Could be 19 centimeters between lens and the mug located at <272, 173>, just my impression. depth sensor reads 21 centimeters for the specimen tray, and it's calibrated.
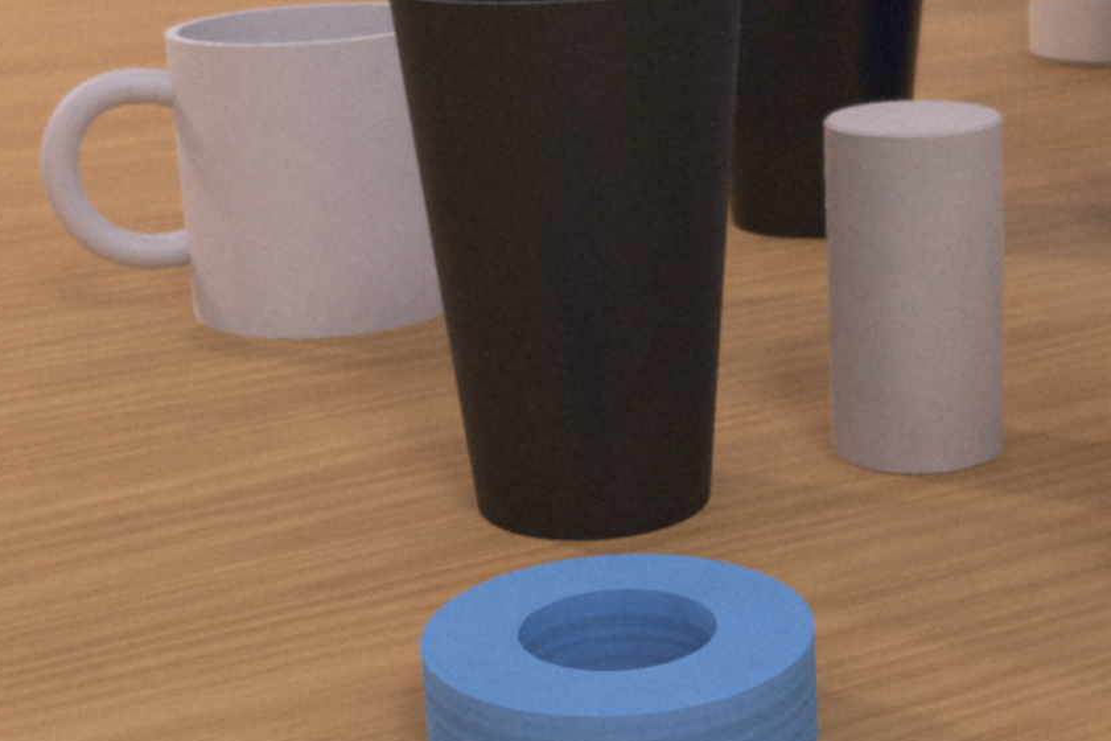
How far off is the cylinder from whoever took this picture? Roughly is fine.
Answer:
46 centimeters
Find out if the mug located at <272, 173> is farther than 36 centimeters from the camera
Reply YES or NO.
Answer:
YES
